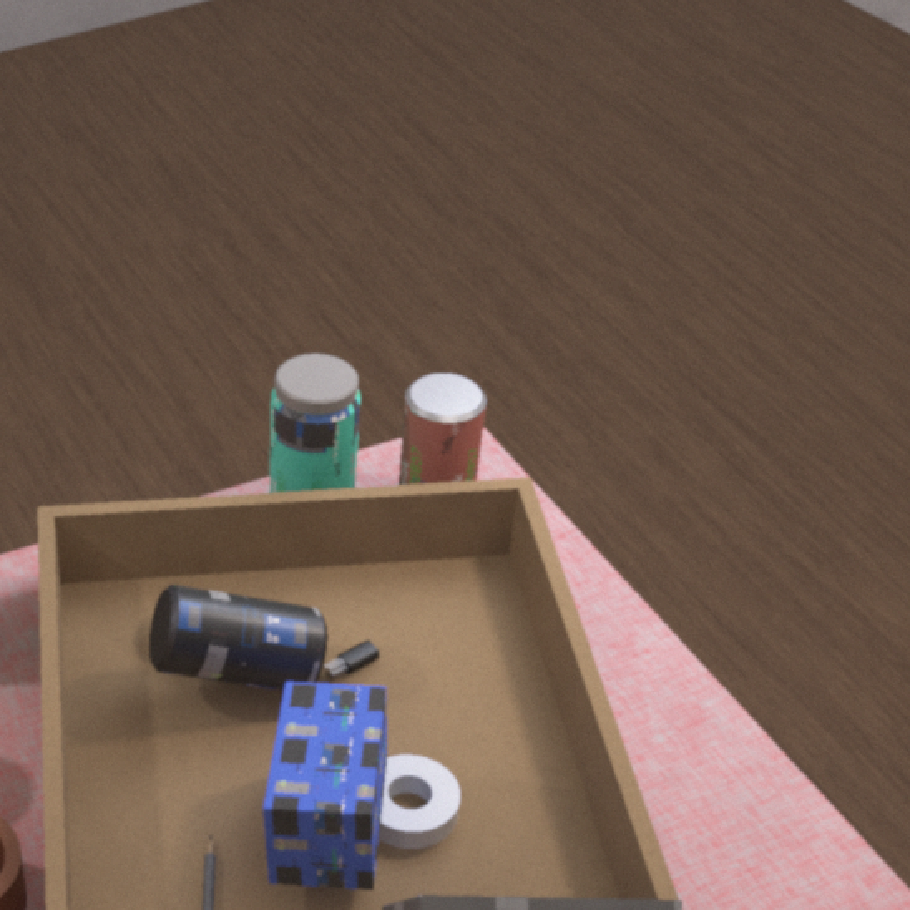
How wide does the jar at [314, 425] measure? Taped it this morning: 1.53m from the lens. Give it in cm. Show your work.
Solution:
Distance: about 153.0 cm (from the question)
Edge pixels: (270, 422), (357, 424)
Span in pixels = sqrt((357 - 270)^2 + (424 - 422)^2) = 87 px
Focal length: about 1760 px
Actual span = distance * span in pixels / focal length = 153.0 * 87 / 1760 = 7.6 cm
